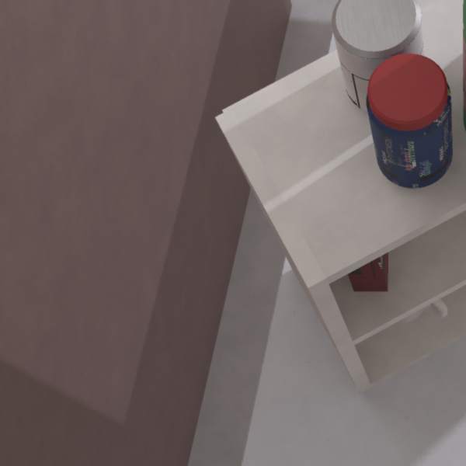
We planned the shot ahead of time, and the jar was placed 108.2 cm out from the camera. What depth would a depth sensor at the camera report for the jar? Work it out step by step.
Distance from the camera ≈ 108.2 cm, as given
There's nothing to calculate: the depth is 108.2 cm.
